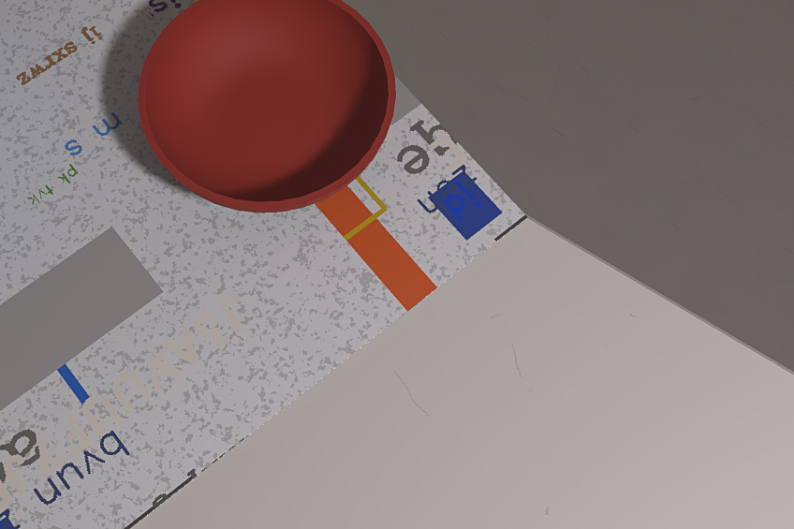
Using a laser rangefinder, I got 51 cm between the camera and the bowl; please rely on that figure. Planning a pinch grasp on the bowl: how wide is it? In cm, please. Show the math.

Distance = 51.0 cm (your figure)
Endpoints: (180, 183), (353, 9)
Size in pixels = √((353 - 180)² + (183 - 9)²) = 245 px
Focal length ≈ 1280 px
Real size = distance × size in pixels / focal length = 51.0 × 245 / 1280 = 9.8 cm
